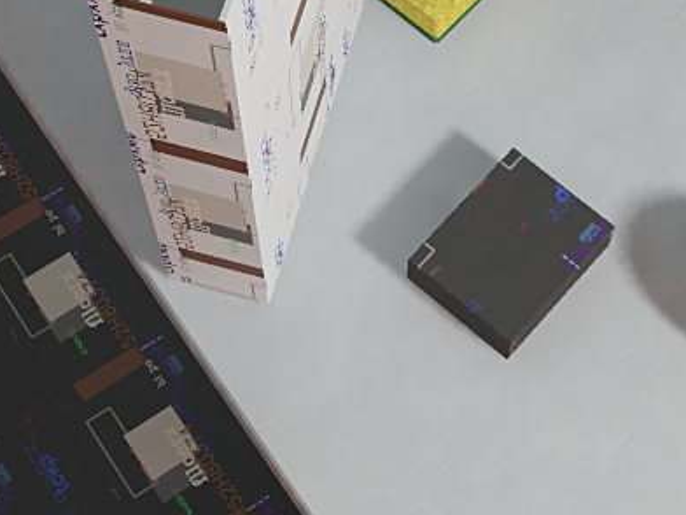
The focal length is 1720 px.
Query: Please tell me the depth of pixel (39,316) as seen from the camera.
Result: 1692 millimeters
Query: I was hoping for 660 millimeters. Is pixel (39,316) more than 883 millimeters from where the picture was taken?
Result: Yes
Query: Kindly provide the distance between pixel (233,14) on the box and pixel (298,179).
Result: 285 millimeters
